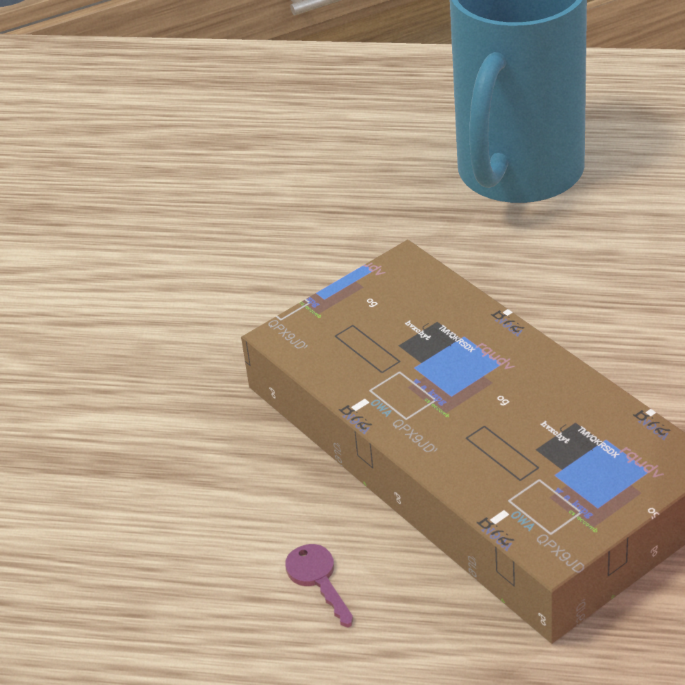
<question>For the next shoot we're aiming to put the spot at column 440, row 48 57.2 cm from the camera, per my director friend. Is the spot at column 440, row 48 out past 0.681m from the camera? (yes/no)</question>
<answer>Yes</answer>
